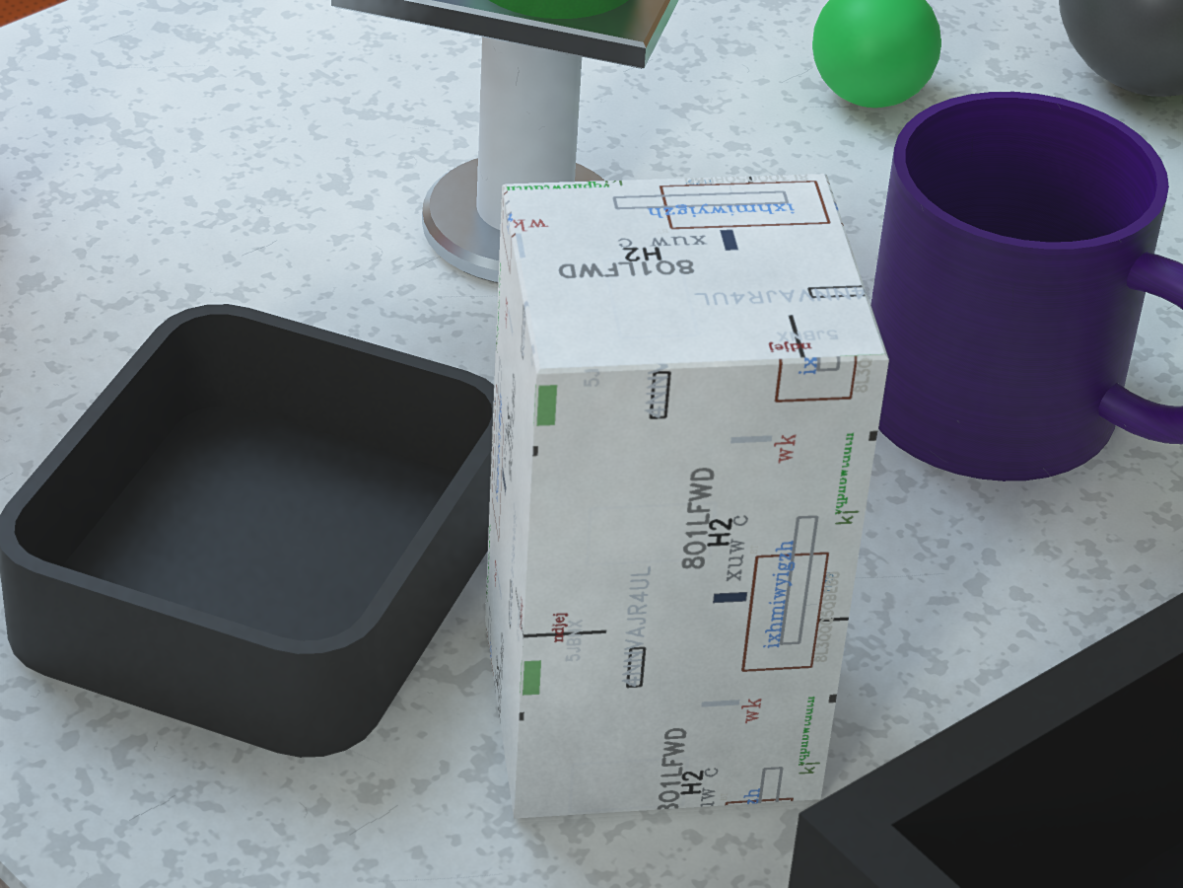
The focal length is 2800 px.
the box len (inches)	5.8
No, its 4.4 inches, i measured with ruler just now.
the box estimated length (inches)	4.4
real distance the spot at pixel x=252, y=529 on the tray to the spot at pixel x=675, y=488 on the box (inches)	4.9
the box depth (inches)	17.5
